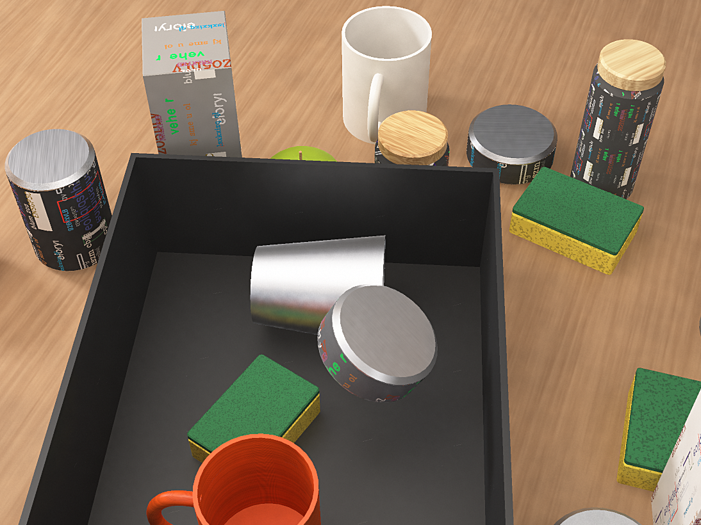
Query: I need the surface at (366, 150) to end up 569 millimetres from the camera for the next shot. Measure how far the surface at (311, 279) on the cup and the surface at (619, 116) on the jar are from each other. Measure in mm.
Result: 304
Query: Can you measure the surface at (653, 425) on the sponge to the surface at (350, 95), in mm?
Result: 429
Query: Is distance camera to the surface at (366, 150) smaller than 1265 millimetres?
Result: Yes.
